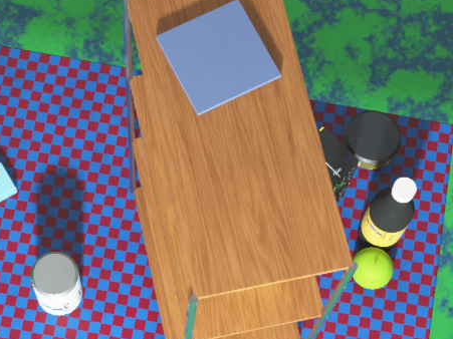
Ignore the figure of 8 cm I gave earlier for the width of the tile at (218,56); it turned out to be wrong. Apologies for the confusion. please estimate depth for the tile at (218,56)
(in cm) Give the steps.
Physical size: about 9.3 cm
Edge pixels: (177, 77), (258, 36)
Apparent size = sqrt((258 - 177)^2 + (77 - 36)^2) = 91 px
Focal length: about 1380 px
Depth = focal length * physical size / apparent size = 1380 * 9.3 / 91 = 141.0 cm
